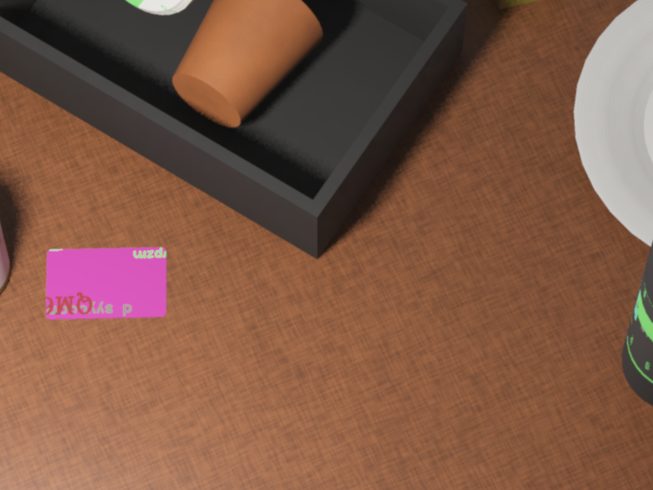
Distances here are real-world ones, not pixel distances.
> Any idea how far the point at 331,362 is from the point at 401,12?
0.27 m
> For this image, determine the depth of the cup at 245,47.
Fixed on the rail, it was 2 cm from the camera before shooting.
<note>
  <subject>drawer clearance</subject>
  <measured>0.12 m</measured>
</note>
It looks closer to 2 m, so I'd double-check that 2 cm.
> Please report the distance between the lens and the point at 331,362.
1.99 m
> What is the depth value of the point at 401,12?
2.07 m
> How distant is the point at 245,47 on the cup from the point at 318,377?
0.24 m
